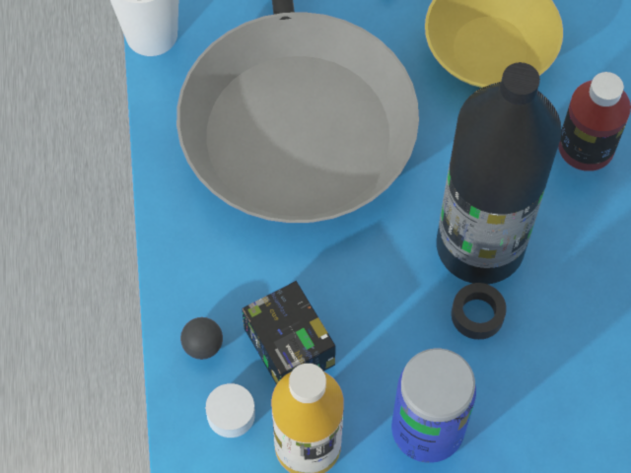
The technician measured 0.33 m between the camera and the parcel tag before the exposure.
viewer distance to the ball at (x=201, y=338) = 1.38 m
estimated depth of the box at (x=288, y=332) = 1.37 m
